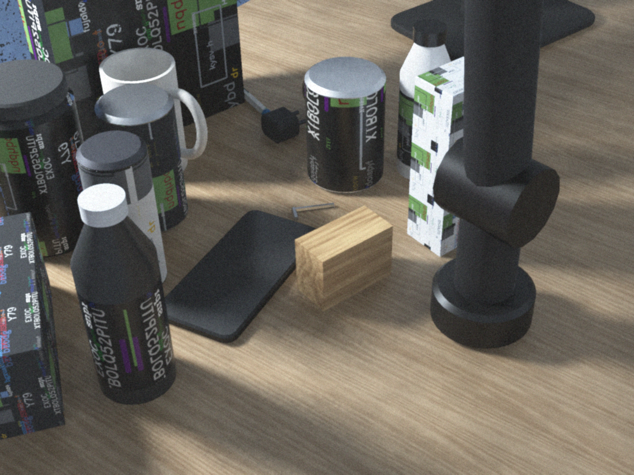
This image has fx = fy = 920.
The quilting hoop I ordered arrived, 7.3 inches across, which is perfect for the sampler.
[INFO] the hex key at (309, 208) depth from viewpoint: 33.6 inches.
